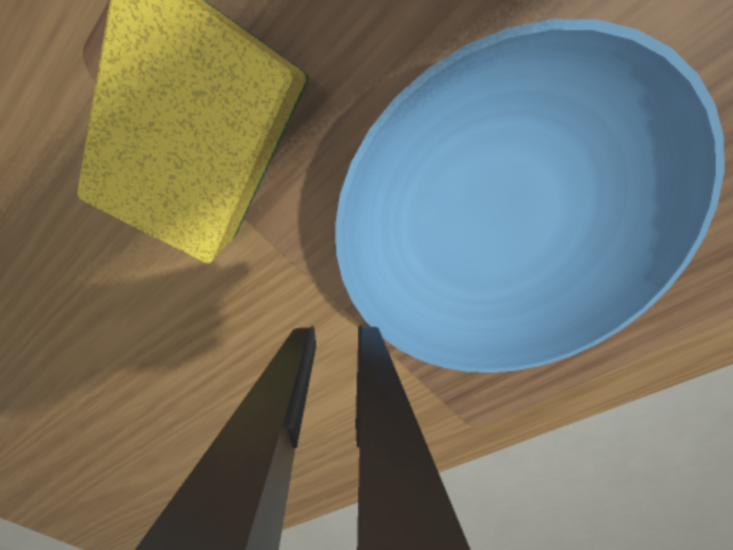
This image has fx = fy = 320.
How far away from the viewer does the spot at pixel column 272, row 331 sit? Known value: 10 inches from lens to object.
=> 10 inches.
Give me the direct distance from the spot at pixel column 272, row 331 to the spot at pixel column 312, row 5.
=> Approx. 8 inches.
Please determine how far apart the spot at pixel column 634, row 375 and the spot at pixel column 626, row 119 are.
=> Approx. 8 inches.
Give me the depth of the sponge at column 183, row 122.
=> Approx. 6 inches.
